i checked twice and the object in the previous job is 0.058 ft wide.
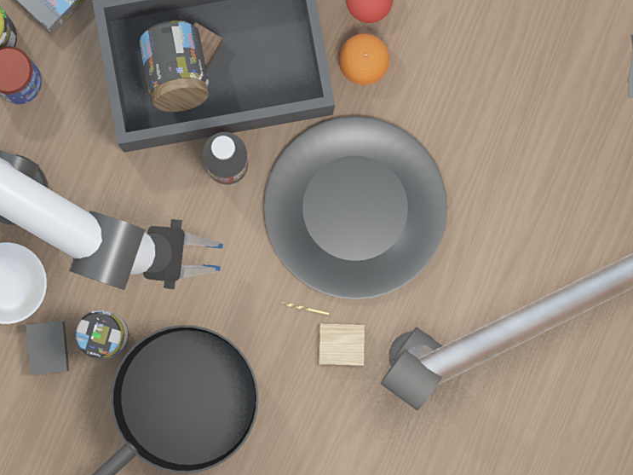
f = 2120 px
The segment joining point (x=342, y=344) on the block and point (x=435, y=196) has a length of 0.8 ft.
